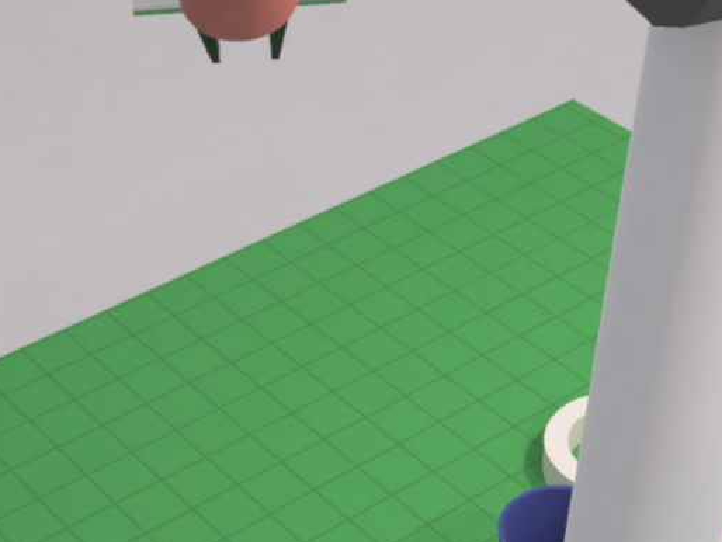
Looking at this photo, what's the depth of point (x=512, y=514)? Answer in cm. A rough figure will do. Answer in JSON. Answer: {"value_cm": 110}
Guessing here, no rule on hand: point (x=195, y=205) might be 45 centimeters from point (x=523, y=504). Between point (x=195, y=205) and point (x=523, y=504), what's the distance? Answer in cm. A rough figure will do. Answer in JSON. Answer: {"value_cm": 205}
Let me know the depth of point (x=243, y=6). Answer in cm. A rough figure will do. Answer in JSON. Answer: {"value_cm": 100}
